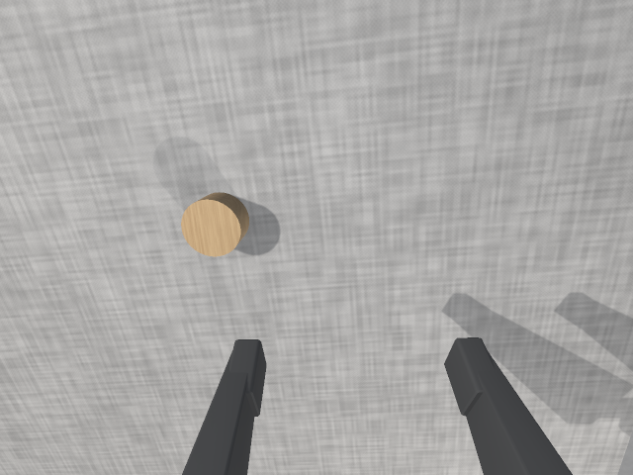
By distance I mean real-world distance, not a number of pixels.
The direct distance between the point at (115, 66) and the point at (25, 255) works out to 165 mm.
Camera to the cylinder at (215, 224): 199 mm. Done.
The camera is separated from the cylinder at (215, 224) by 199 mm.
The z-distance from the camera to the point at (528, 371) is 257 mm.
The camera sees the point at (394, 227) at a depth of 219 mm.
